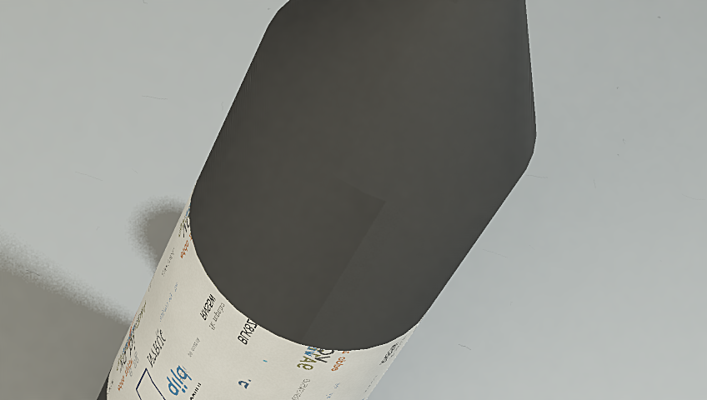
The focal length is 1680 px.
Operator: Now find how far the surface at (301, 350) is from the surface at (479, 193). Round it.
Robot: Somewhere around 3 in.
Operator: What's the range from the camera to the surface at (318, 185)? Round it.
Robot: Roughly 19 in.
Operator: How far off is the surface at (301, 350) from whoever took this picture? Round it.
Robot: I'd say 21 in.
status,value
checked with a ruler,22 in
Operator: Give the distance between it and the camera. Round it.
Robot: The answer is 22 in.
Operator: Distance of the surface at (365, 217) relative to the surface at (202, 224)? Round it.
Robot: 3 in
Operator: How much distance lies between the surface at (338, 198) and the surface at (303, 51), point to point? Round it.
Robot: I get 2 in.
